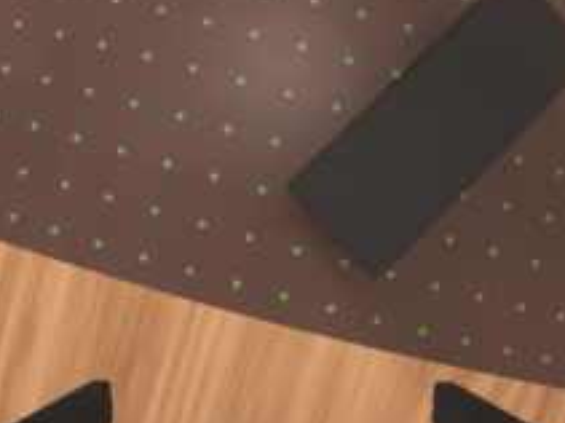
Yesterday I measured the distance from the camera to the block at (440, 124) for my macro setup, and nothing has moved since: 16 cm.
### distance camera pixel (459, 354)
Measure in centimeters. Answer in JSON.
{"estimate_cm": 20.8}

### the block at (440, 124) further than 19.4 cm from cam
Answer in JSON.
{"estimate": false}

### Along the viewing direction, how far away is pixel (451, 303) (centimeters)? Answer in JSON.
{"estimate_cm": 20.7}

